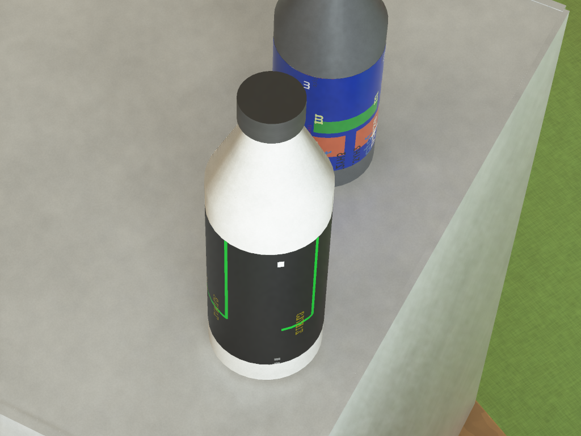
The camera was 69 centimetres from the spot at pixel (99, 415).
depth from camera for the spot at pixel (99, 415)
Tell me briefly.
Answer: It's 69 centimetres, as stated.
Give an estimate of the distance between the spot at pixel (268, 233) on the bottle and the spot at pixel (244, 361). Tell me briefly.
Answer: It comes to 10 centimetres.
